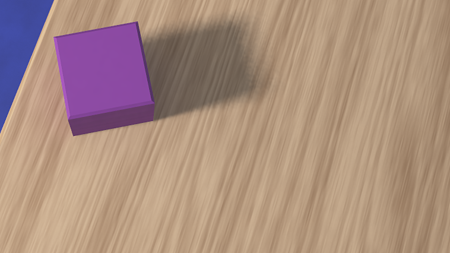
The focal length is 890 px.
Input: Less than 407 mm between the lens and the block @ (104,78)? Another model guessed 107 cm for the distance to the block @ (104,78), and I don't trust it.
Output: yes
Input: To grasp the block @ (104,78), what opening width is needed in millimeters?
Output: Approximately 30 mm.
